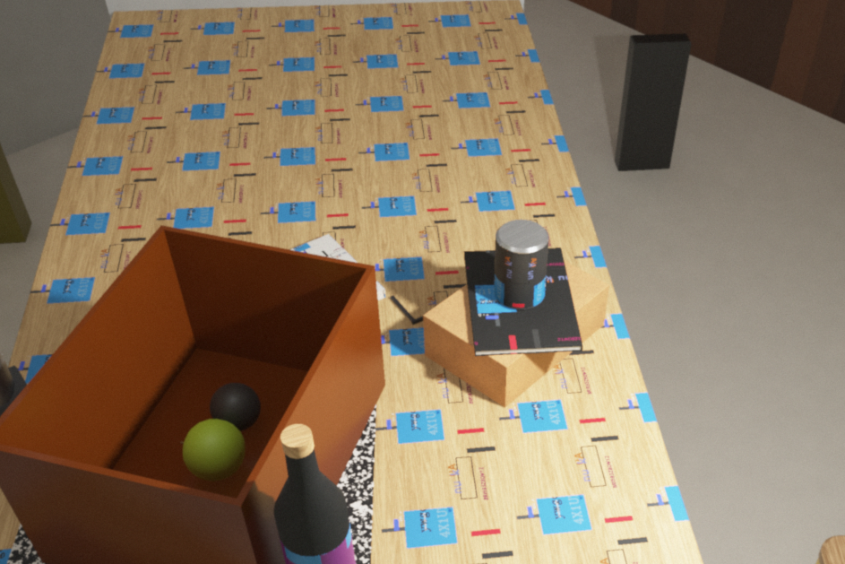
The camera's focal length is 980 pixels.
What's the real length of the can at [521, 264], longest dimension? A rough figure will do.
About 12 cm
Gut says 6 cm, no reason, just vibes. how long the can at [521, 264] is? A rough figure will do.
About 12 cm
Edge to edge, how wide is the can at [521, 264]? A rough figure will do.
About 7 cm
